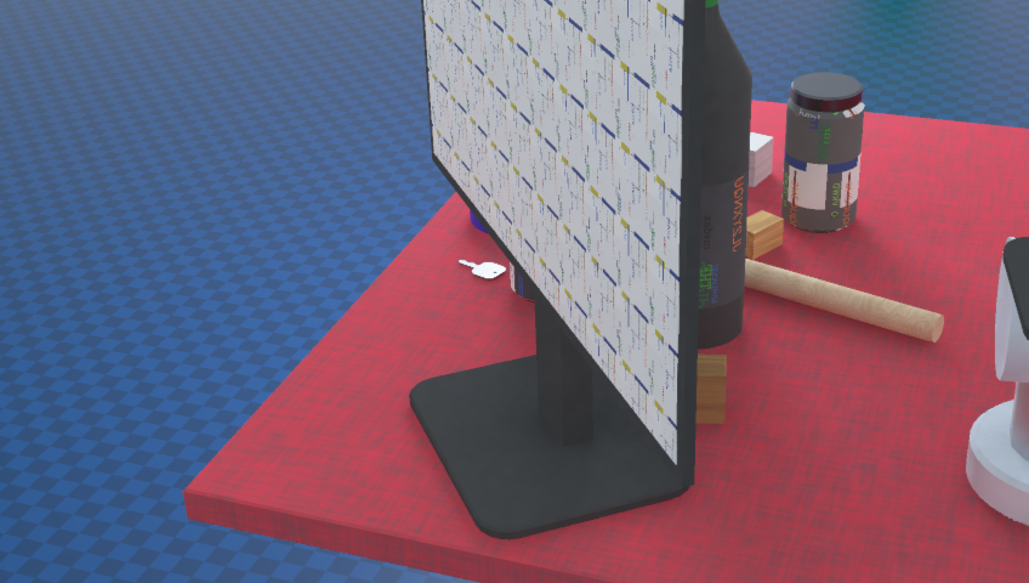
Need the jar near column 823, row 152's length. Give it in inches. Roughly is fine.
Roughly 6 inches
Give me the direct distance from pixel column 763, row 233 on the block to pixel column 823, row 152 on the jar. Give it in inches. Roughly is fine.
Roughly 4 inches
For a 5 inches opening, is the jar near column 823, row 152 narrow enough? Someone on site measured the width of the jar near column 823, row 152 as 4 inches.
Yes
